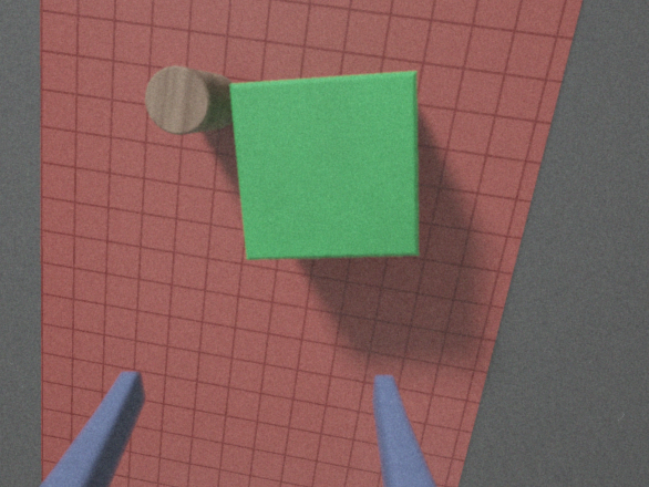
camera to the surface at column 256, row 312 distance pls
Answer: 0.226 meters
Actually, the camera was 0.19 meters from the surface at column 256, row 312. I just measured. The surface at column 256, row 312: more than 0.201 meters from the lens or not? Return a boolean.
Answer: false
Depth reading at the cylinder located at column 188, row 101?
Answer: 0.138 meters
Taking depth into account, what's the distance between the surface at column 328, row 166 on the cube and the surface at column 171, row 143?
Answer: 0.074 meters
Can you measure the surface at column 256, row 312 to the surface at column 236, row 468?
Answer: 0.069 meters
